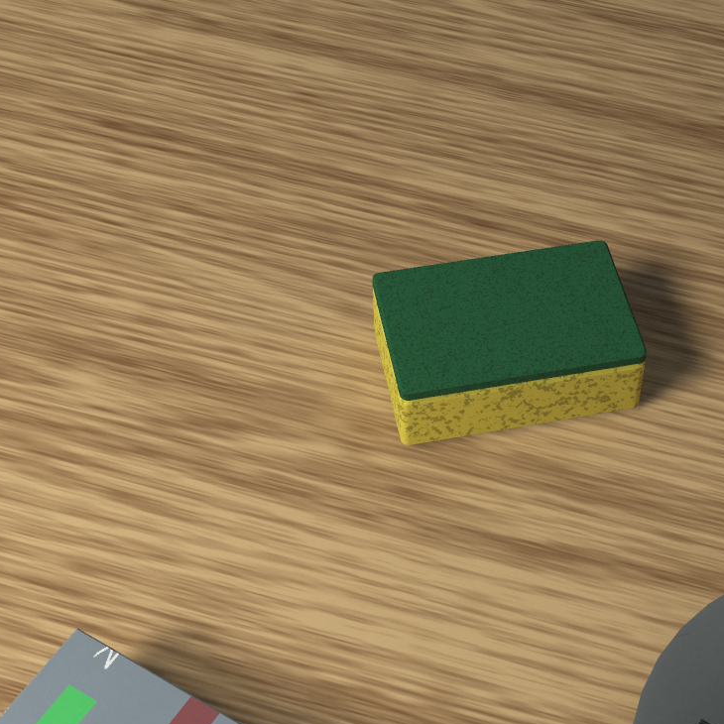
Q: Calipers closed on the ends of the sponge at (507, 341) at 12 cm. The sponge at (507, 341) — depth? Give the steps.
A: Real span: about 12.0 cm (your figure)
Edges: (382, 360), (633, 319)
Span in the image = sqrt((633 - 382)^2 + (360 - 319)^2) = 254 px
Focal length: about 1650 px
Distance = focal length * real span / span in the image = 1650 * 12.0 / 254 = 78.0 cm
